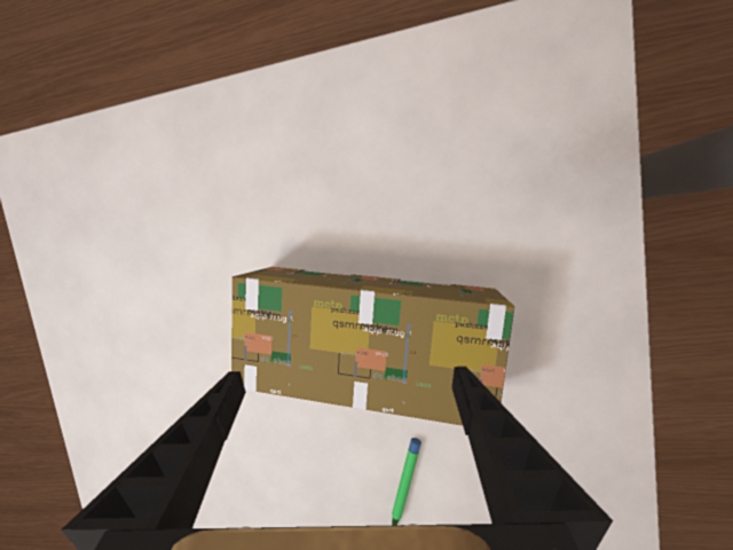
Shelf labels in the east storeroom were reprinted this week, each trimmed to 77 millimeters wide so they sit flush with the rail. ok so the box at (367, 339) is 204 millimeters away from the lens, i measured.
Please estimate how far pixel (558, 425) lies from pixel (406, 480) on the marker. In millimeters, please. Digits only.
123
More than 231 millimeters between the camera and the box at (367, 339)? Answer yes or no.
no
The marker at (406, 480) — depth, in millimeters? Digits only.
266
